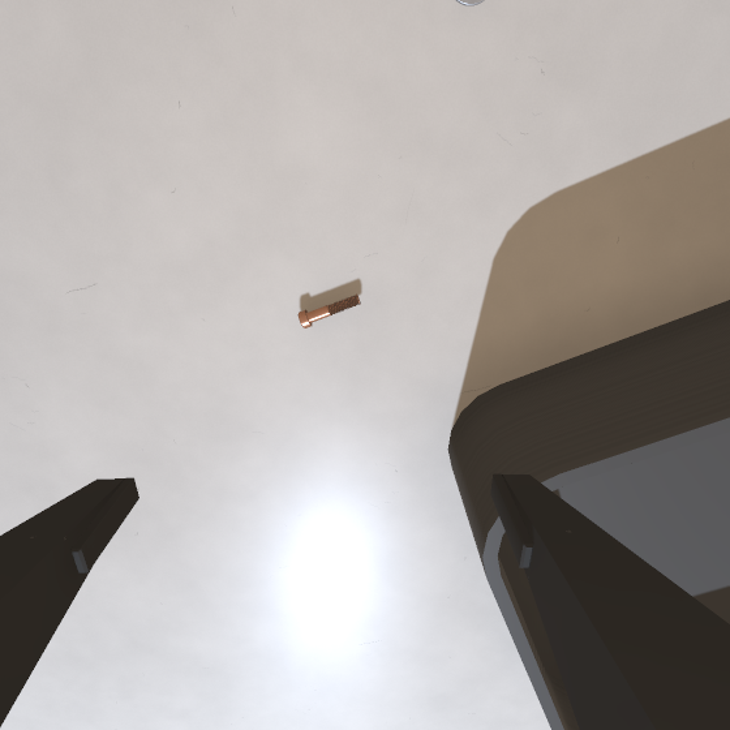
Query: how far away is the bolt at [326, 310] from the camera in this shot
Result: ~23.2 cm
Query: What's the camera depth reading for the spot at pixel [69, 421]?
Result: ~26.4 cm
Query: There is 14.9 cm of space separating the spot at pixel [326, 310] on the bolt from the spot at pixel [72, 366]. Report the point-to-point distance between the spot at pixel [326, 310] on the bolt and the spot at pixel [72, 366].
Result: 14.9 cm
